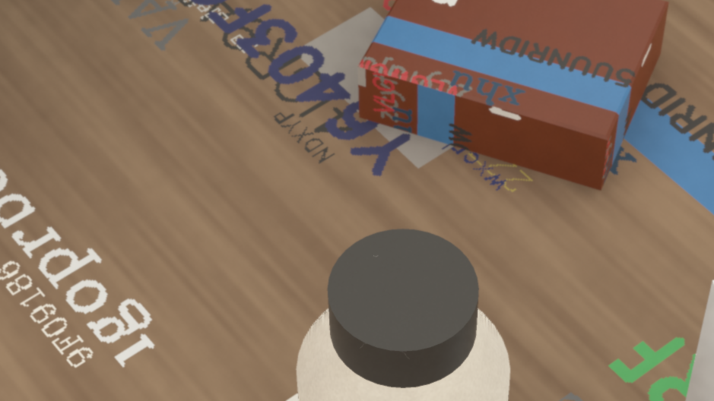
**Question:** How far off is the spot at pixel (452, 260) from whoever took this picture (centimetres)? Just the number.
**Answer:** 36.6

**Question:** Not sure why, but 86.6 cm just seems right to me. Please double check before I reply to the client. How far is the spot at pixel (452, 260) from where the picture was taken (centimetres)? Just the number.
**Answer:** 36.6

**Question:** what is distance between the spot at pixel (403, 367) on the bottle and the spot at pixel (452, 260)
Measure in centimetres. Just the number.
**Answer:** 2.5

